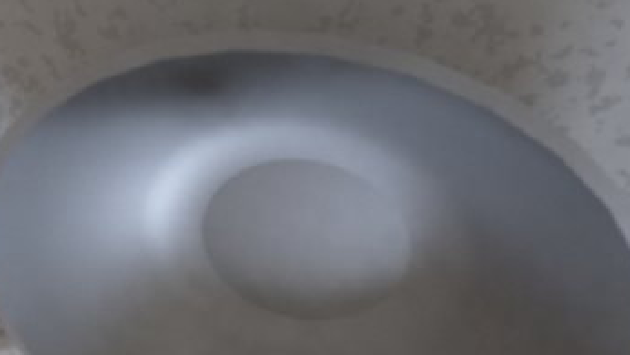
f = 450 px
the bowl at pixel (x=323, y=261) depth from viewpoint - 0.147 m
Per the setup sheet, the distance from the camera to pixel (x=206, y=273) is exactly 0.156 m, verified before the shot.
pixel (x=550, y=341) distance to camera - 0.119 m
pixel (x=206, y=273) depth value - 0.156 m
